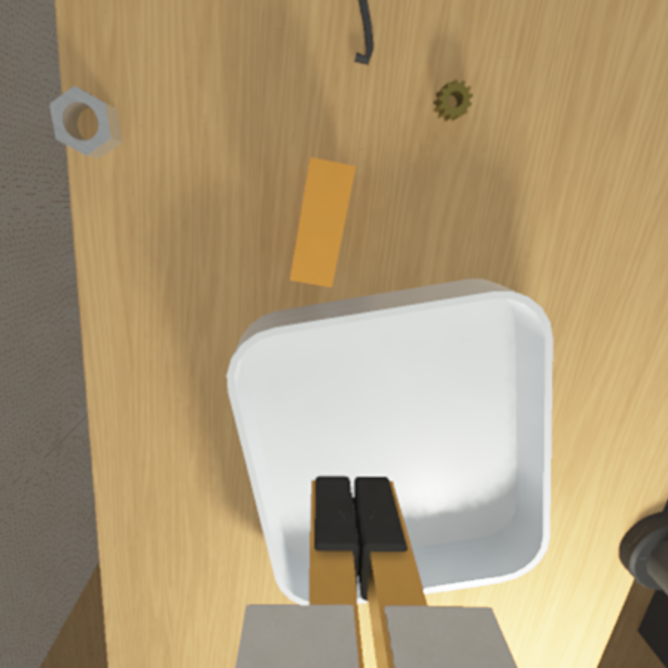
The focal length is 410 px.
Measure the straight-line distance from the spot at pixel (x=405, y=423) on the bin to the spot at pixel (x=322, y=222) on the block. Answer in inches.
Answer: 8.2 inches
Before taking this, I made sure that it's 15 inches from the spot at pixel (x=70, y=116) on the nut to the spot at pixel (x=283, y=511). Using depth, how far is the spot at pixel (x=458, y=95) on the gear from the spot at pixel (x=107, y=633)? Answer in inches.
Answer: 24.7 inches
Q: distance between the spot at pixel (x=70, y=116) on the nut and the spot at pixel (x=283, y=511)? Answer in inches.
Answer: 15 inches
